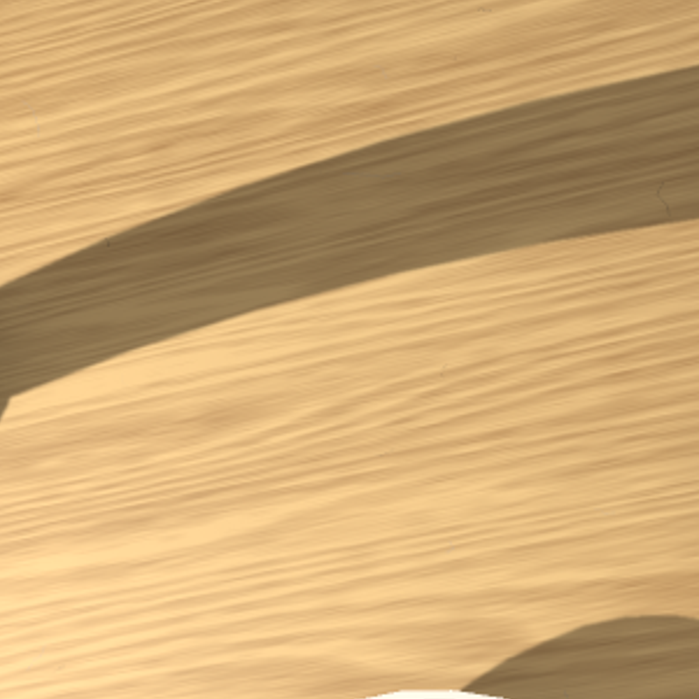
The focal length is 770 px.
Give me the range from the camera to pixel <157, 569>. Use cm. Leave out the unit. 34.4
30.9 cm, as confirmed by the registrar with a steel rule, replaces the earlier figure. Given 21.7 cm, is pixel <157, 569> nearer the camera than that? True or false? false
